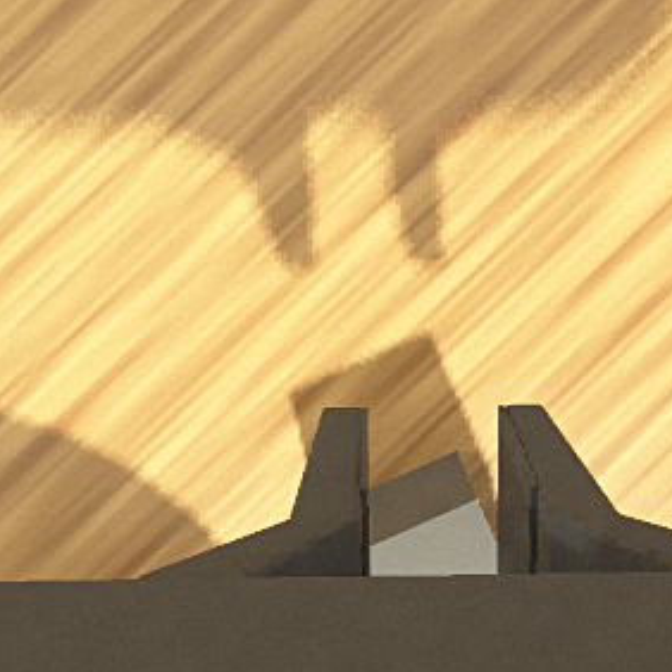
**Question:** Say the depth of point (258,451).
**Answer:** 169 mm

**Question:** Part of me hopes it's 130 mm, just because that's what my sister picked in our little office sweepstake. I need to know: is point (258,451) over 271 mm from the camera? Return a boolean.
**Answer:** False

